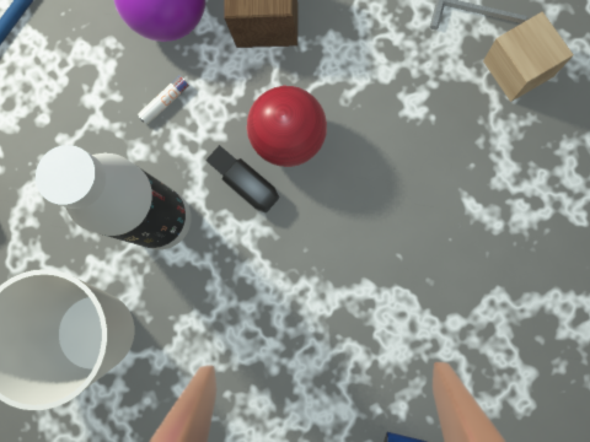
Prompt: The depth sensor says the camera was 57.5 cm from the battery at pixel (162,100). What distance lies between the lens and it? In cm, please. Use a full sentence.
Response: The battery at pixel (162,100) is at a depth of 57.5 cm.

